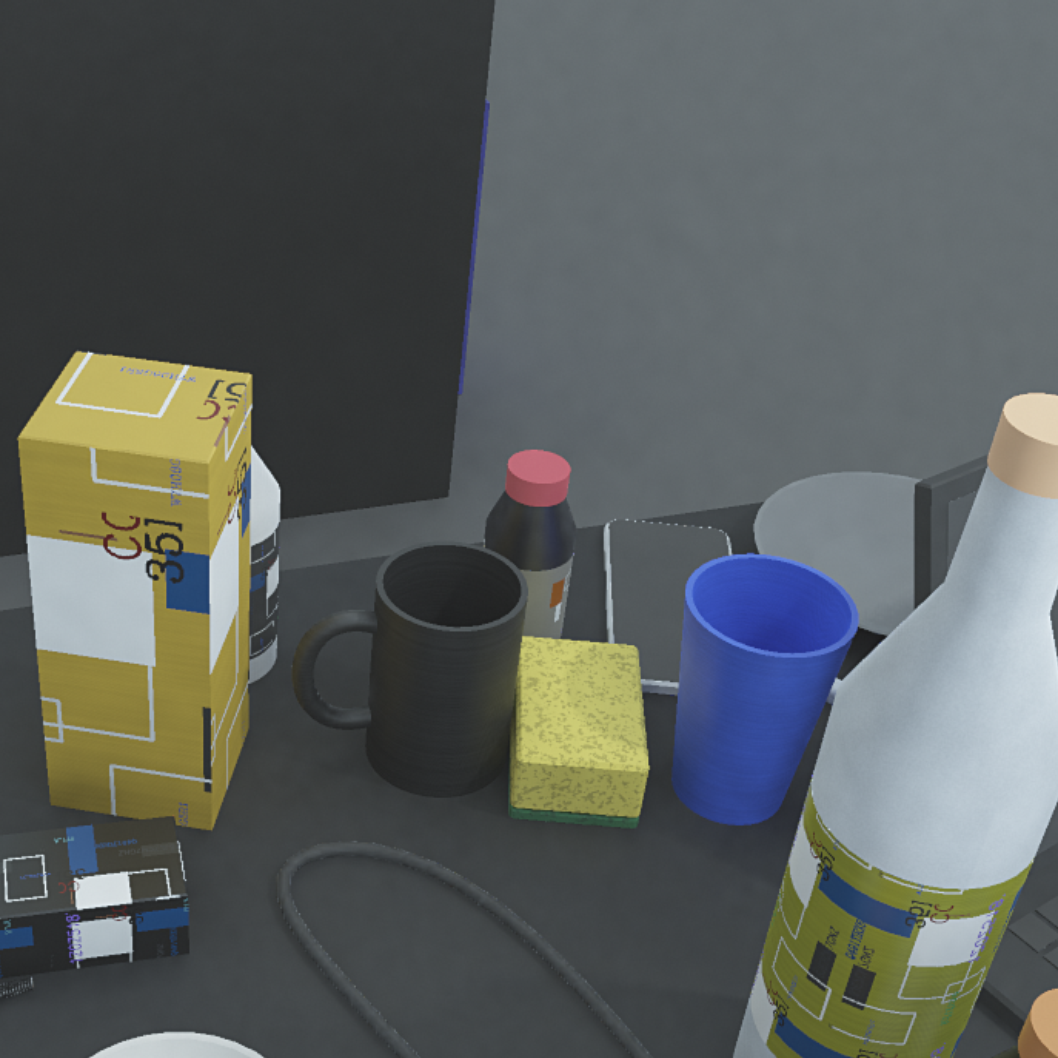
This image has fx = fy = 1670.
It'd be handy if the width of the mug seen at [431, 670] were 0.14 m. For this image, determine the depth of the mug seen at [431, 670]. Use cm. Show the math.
Actual size: about 9.9 cm
Opposite edges: (296, 649), (516, 679)
Size in the image = sqrt((516 - 296)^2 + (679 - 649)^2) = 222 px
Depth = focal length * actual size / size in the image = 1670 * 9.9 / 222 = 74.5 cm
